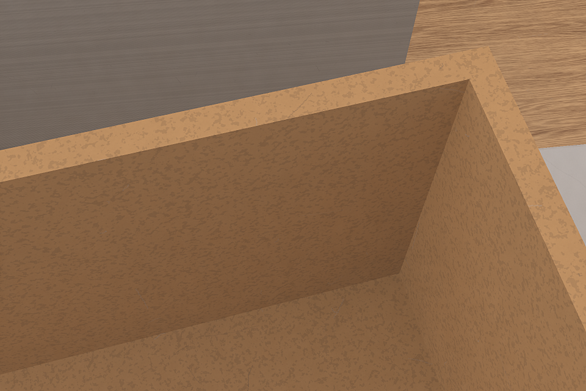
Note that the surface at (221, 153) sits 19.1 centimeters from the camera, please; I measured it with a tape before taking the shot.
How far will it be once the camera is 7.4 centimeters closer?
11.7 centimeters
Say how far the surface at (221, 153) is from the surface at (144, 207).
2.7 centimeters
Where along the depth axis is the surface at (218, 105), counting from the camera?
18.7 centimeters
